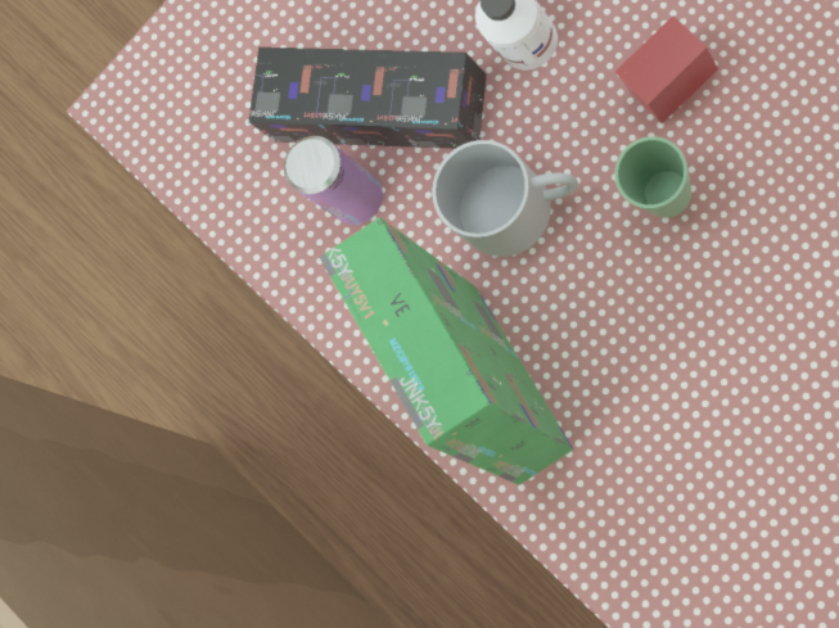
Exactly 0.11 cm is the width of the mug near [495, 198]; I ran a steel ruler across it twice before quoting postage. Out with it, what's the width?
That 0.11 cm doesn't fit this picture. I'd estimate 0.11 m.
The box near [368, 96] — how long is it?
Roughly 0.22 m.
